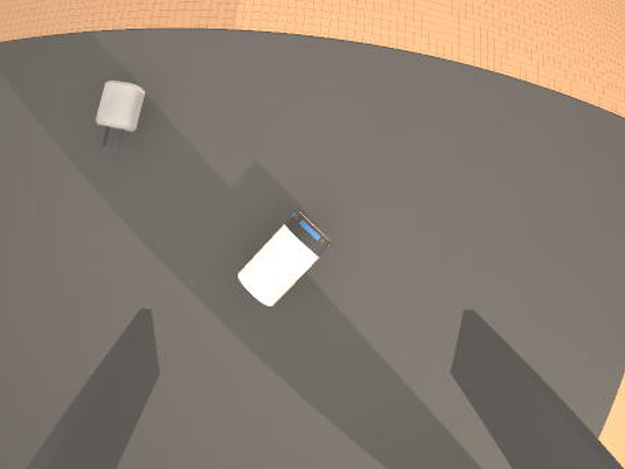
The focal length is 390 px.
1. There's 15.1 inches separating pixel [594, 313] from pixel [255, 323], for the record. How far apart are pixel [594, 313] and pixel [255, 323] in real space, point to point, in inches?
15.1
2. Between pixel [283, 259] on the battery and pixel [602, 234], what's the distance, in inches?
14
